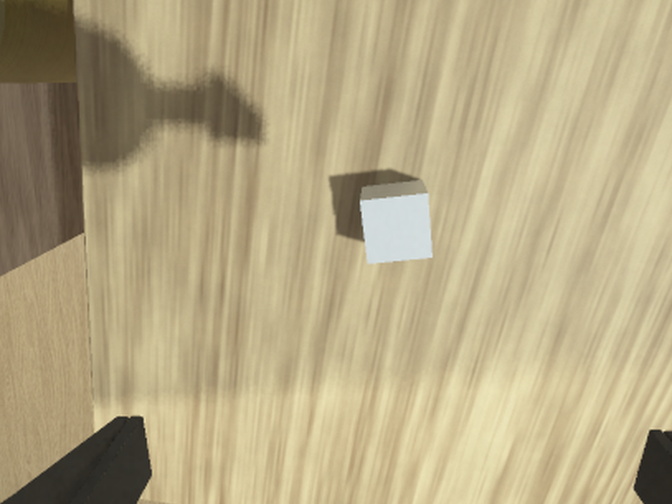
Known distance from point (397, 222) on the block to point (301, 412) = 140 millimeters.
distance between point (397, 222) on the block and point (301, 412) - 140 millimeters.
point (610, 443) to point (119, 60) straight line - 333 millimeters.
